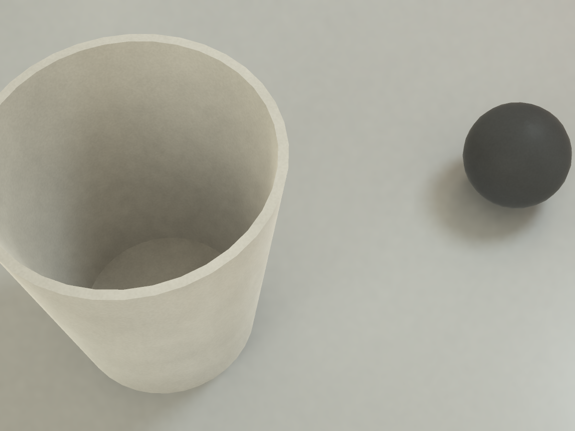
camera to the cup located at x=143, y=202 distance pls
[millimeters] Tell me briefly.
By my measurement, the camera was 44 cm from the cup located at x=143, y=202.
440 millimeters from the camera.

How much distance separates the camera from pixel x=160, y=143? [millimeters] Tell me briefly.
That's 413 millimeters.

